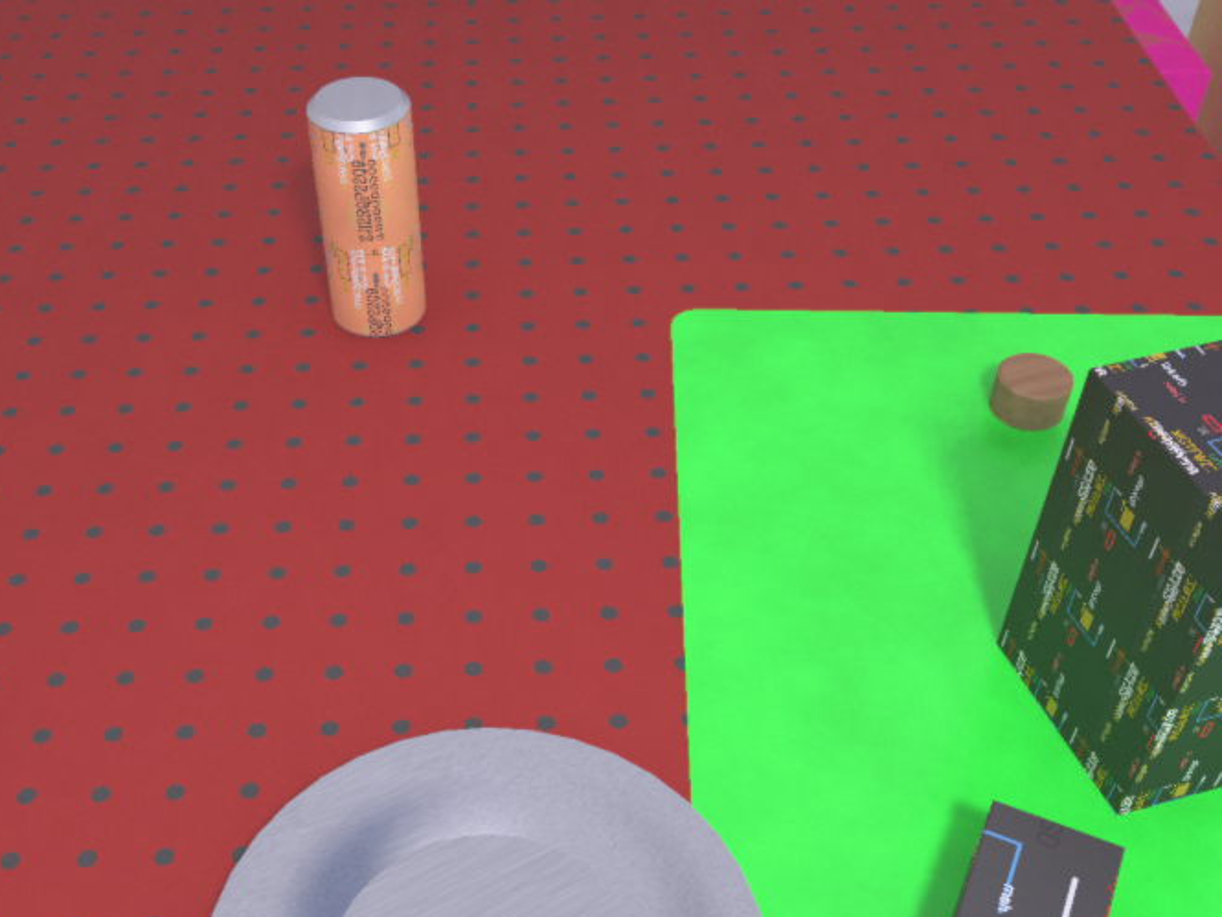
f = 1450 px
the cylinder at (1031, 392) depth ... 72.9 cm
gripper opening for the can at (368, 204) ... 5 cm
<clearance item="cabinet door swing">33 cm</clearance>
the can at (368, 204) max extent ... 13.9 cm
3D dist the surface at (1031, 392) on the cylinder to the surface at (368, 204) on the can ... 35 cm
